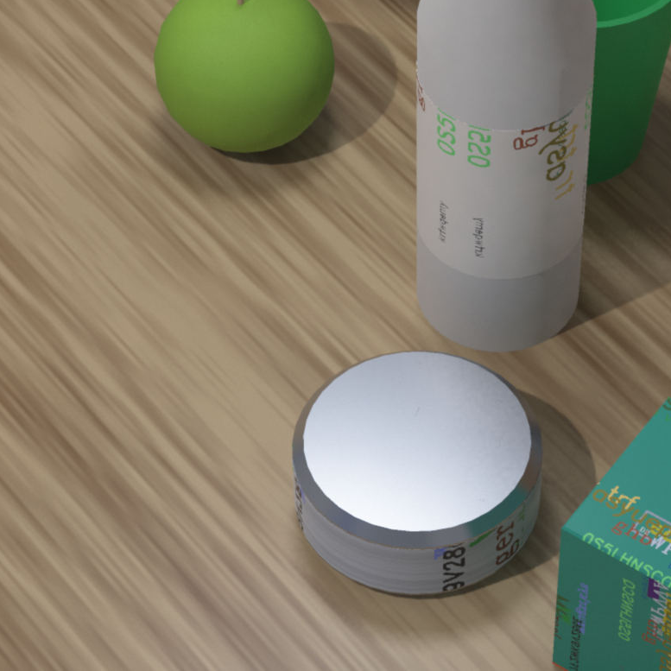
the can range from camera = 95.9 cm
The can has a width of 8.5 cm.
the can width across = 8.5 cm
